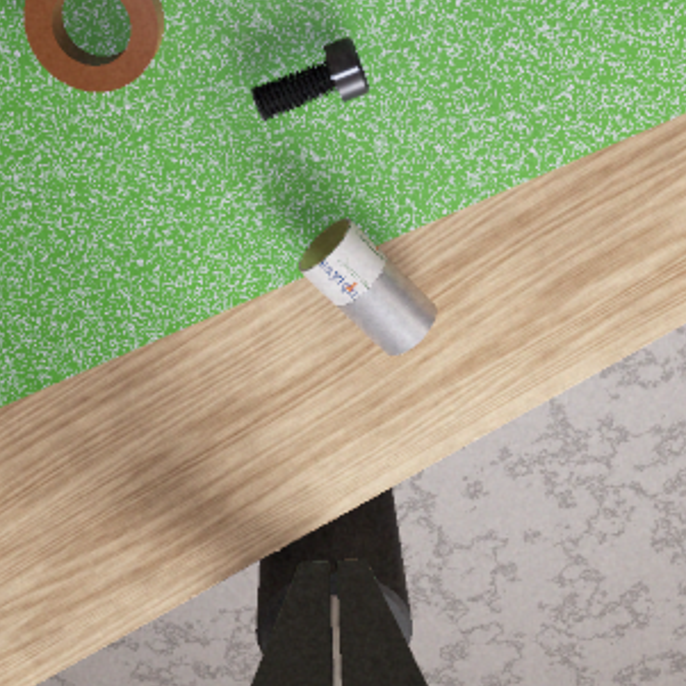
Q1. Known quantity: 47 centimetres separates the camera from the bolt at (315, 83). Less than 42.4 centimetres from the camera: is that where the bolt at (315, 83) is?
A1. no

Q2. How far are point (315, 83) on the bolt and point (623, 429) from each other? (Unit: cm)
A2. 165 centimetres

